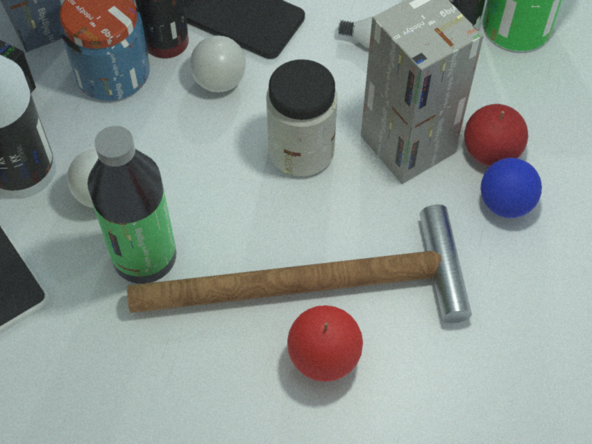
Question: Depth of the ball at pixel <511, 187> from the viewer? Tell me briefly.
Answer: About 0.943 m.

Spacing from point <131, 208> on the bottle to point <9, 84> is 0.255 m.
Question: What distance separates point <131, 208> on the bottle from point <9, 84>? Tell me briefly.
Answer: Based on your figure, 0.255 m.

